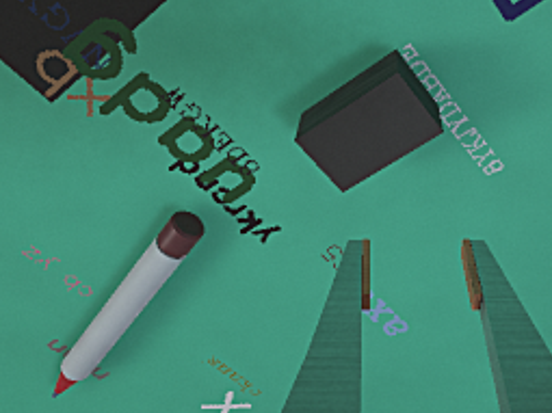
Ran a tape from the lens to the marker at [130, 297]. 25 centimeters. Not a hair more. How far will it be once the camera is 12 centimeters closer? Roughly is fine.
13 centimeters
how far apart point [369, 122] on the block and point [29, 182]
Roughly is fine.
14 centimeters
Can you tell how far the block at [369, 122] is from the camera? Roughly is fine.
18 centimeters
